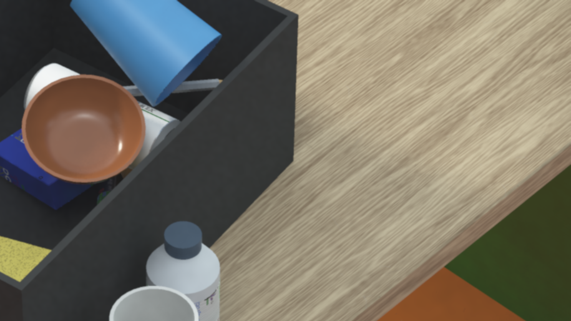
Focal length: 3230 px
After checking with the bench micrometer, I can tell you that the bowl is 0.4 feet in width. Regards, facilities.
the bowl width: 0.4 feet.
